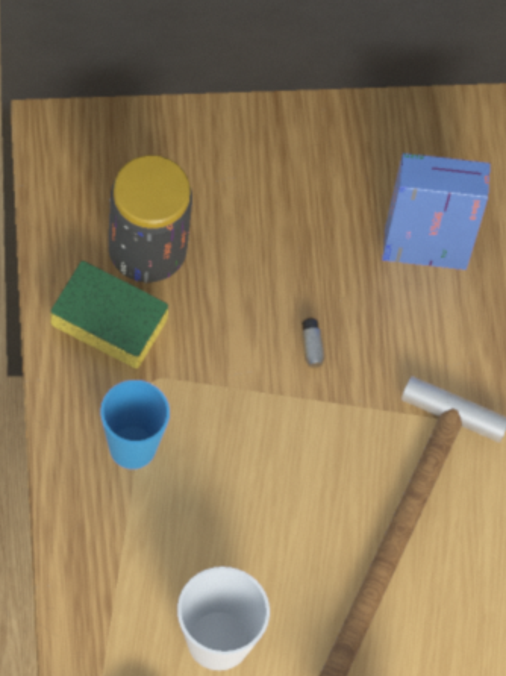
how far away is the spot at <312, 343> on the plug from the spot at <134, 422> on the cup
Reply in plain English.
Somewhere around 0.2 meters.
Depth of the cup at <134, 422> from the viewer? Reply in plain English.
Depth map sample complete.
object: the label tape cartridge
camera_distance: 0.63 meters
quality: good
Estimated at 3.19 meters.
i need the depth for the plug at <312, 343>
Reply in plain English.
3.23 meters from the camera.
